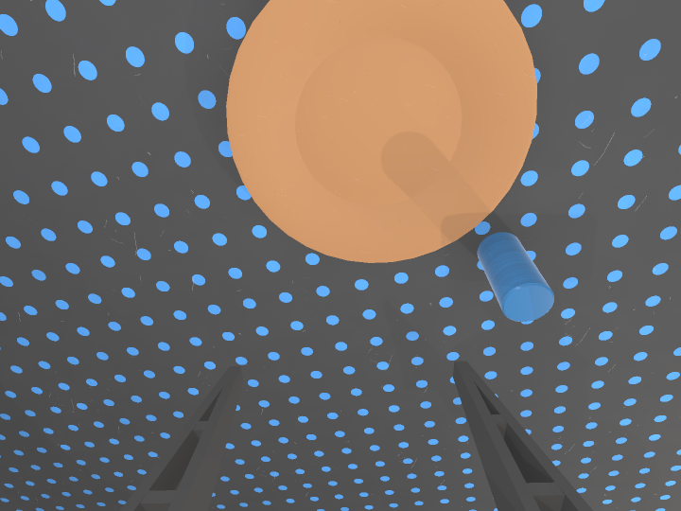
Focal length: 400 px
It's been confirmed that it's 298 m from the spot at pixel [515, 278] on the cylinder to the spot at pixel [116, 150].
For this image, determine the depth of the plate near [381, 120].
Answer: 273 millimeters
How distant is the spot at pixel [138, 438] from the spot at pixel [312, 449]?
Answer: 215 millimeters
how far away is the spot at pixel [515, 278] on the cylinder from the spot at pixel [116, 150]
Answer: About 298 millimeters, going by the photo. Is 298 m a typo?
